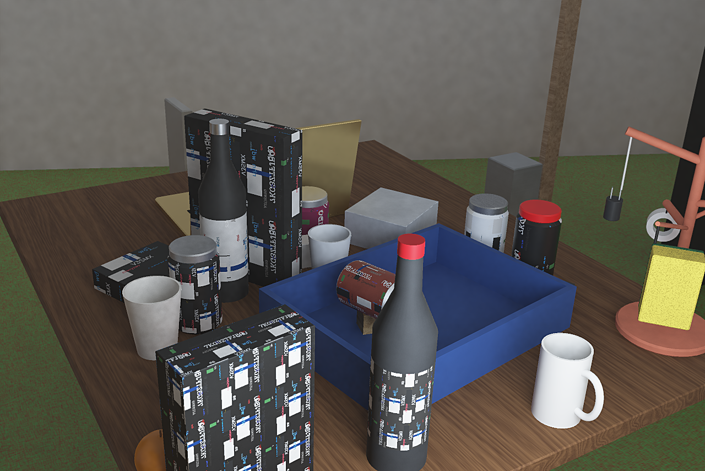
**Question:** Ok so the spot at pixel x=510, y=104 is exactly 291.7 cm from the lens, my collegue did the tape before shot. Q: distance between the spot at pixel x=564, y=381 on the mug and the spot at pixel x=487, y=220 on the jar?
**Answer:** It comes to 32.3 cm.

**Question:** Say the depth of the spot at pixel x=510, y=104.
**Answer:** Depth: 291.7 cm.

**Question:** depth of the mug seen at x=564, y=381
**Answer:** 74.8 cm.

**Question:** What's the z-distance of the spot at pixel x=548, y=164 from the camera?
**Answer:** It's 233.3 cm away.

